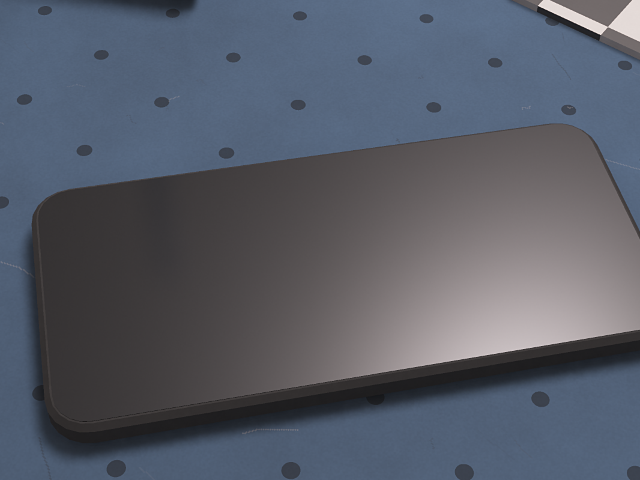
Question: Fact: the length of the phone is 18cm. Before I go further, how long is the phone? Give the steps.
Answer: Physical size ≈ 18.0 cm (given)
No estimate is needed, so the answer is 18.0 cm.
